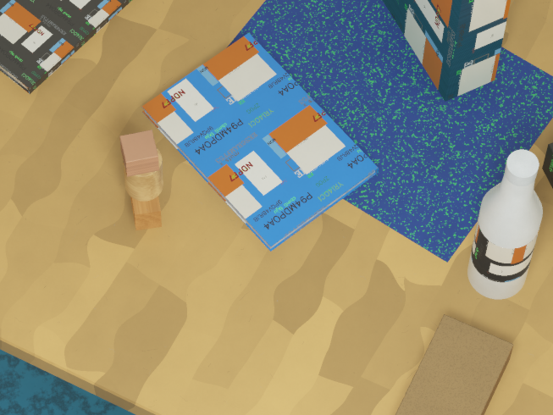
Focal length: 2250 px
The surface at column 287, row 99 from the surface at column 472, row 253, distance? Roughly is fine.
0.3 meters
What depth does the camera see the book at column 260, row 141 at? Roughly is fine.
2.3 meters
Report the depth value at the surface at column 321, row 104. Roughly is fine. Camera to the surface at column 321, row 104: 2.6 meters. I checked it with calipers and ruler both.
2.6 meters
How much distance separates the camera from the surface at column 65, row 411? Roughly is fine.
3.4 meters
